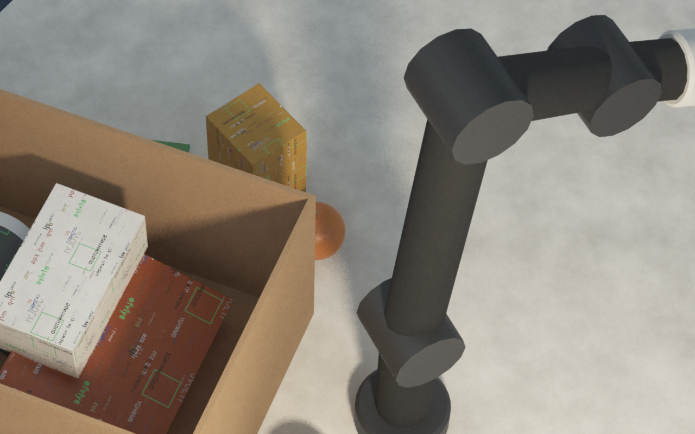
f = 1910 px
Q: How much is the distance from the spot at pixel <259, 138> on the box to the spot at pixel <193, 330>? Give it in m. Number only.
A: 0.21
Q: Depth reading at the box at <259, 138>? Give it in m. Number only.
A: 1.97
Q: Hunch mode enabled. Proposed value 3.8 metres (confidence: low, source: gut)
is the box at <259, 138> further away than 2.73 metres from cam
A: Nope.
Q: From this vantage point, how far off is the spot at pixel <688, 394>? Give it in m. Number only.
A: 1.96
